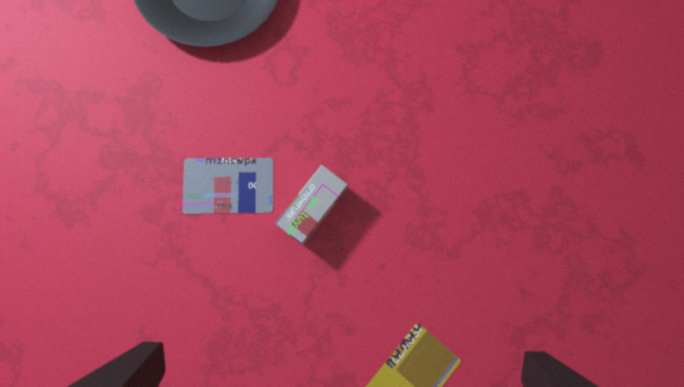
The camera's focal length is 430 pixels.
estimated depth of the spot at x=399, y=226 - 41.9 centimetres
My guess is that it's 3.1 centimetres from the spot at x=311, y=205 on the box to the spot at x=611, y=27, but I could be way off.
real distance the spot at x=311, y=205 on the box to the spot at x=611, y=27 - 37.2 centimetres
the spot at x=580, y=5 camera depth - 46 centimetres
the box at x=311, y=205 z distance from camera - 38.9 centimetres
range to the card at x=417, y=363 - 40.1 centimetres
